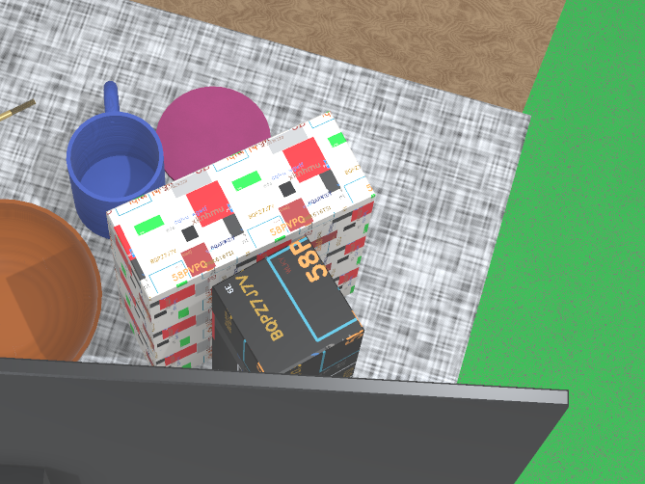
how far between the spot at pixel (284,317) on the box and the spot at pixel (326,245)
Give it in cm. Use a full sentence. Taking depth into account, the spot at pixel (284,317) on the box and the spot at pixel (326,245) are 8.9 cm apart.
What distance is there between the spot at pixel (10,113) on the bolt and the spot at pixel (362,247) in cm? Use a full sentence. In the real scene, the spot at pixel (10,113) on the bolt and the spot at pixel (362,247) are separated by 30.2 cm, point to point.
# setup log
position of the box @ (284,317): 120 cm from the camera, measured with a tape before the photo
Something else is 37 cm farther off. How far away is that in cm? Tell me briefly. Going by the figure you gave, it's 157 cm.
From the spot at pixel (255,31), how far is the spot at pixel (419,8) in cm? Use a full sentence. The Euclidean distance from the spot at pixel (255,31) to the spot at pixel (419,8) measures 21.8 cm.
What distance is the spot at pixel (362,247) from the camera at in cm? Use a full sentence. The distance from the camera to the spot at pixel (362,247) is 132 cm.
